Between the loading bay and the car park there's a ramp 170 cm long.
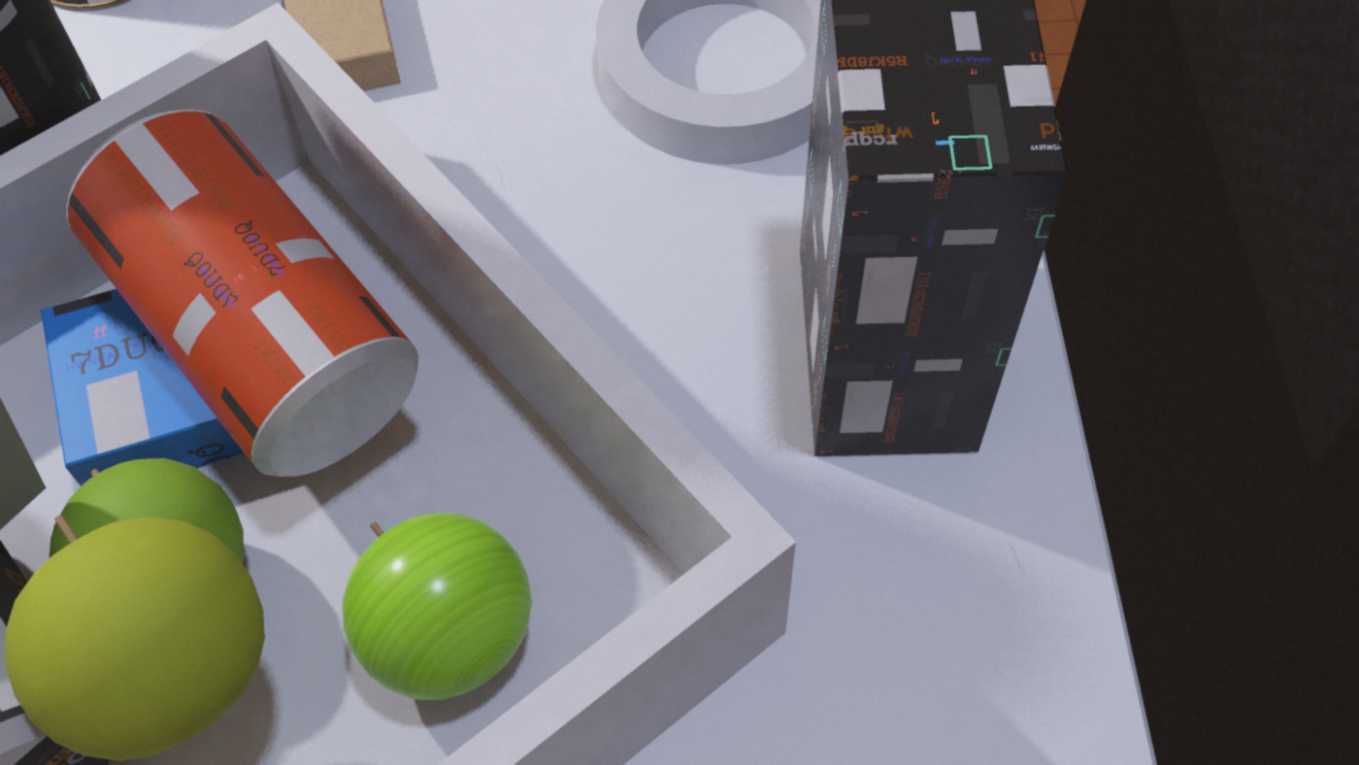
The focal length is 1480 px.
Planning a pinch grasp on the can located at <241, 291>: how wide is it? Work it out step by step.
Depth ~ 49.9 cm
Opposite edges: (163, 349), (314, 228)
Span in pixels = sqrt((314 - 163)**2 + (349 - 228)**2) = 193 px
Actual span = depth * span in pixels / focal length = 49.9 * 193 / 1480 = 6.5 cm
